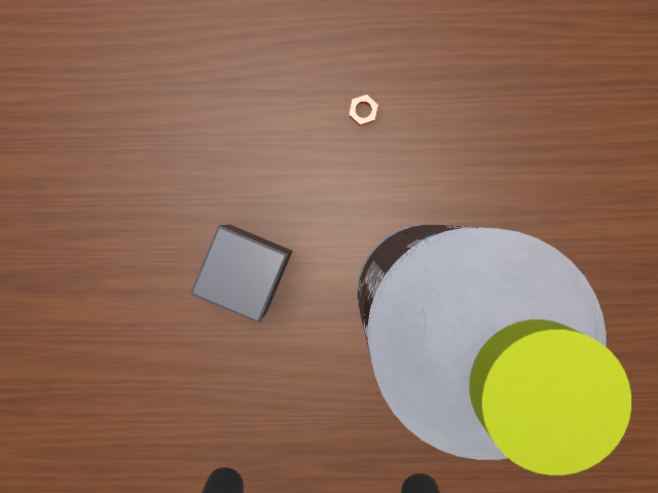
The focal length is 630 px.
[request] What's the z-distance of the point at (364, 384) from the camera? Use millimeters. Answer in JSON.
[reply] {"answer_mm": 325}
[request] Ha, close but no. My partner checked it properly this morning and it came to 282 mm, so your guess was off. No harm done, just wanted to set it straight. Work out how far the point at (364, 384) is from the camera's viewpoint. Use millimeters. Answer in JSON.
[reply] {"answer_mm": 282}
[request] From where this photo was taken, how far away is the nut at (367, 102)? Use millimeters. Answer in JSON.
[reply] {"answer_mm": 271}
